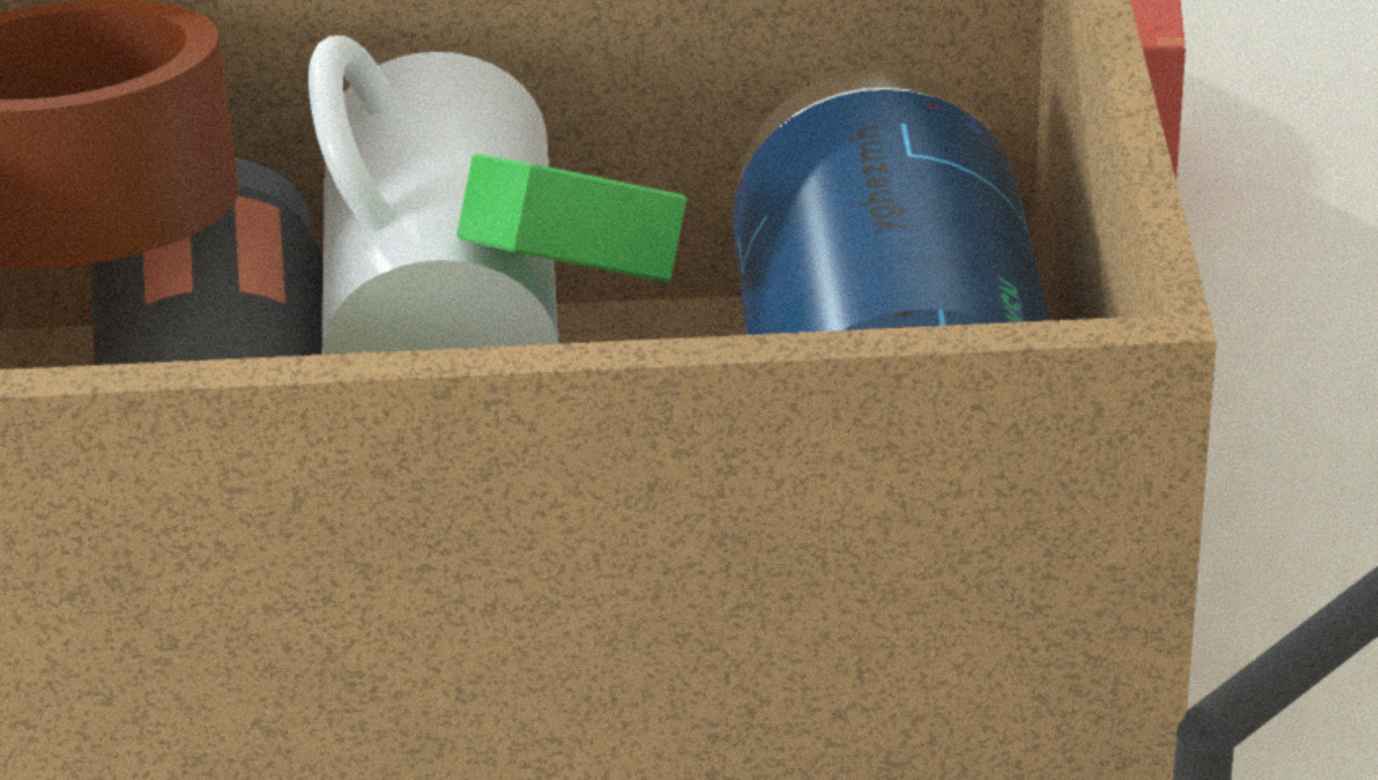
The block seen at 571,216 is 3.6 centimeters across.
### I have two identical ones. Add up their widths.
7.2 centimeters

